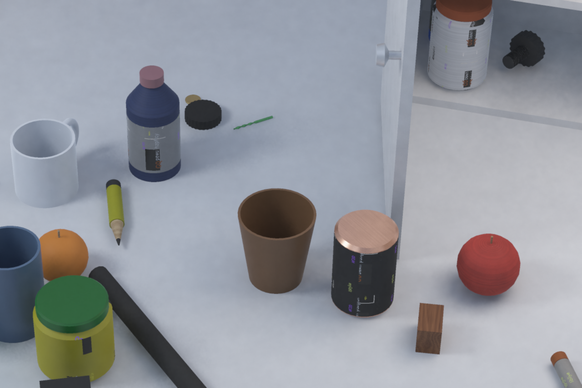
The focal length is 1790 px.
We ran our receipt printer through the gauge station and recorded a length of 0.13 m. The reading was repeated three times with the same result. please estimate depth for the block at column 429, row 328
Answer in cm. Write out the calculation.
Physical size ≈ 5.7 cm
Edges: (427, 353), (432, 304)
Size in the image = √((432 − 427)² + (353 − 304)²) = 49 px
Depth = focal length × physical size / size in the image = 1790 × 5.7 / 49 = 208.2 cm
